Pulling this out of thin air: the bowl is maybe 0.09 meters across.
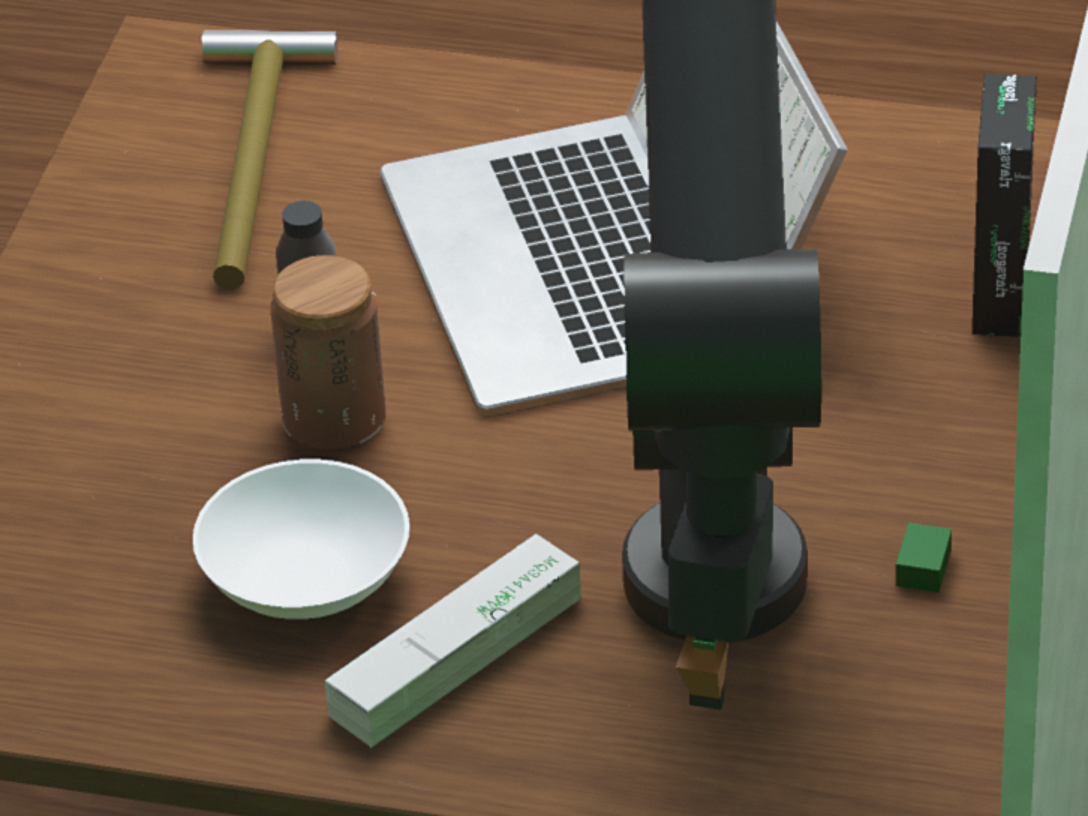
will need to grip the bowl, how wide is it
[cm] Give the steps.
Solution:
Depth ≈ 310.2 cm
Opposite edges: (194, 540), (406, 540)
Size in pixels = 406 - 194 = 212 px
Focal length ≈ 4330 px
True size = depth * size in pixels / focal length = 310.2 * 212 / 4330 = 15.2 cm
